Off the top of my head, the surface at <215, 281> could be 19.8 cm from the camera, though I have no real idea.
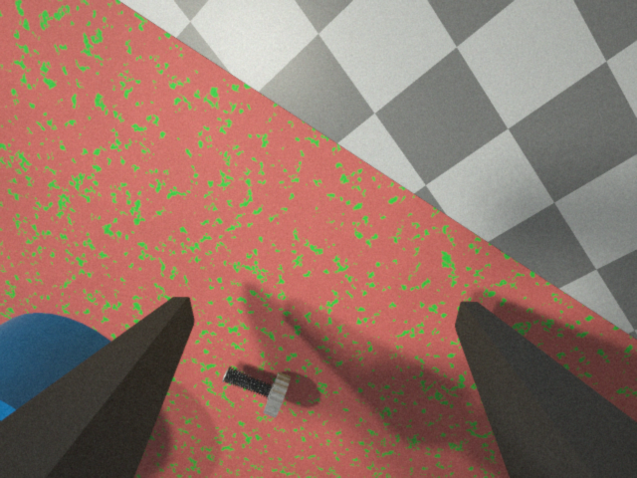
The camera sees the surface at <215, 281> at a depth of 15.8 cm.
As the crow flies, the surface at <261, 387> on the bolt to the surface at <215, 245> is 7 cm.
